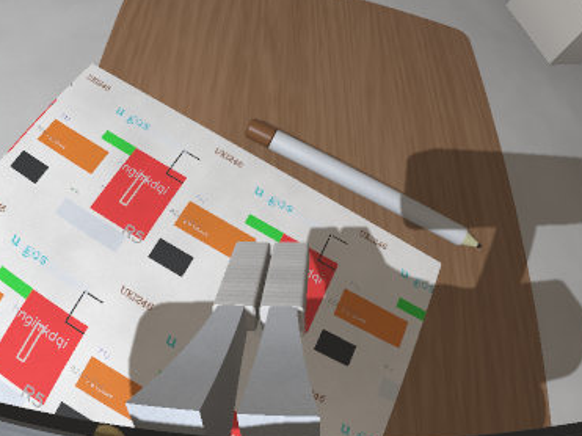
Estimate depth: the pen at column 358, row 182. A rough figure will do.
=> about 22 centimetres
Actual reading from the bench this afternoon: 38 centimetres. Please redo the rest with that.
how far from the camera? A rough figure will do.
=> 38 centimetres
